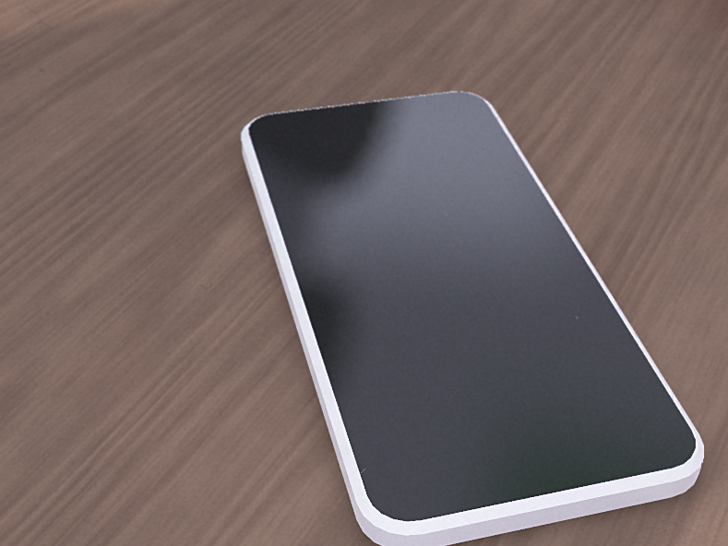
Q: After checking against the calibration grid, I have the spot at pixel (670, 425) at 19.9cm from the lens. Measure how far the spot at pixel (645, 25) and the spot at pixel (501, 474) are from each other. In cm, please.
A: About 18.1 cm.
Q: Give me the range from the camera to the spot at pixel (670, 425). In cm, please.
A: 19.9 cm.
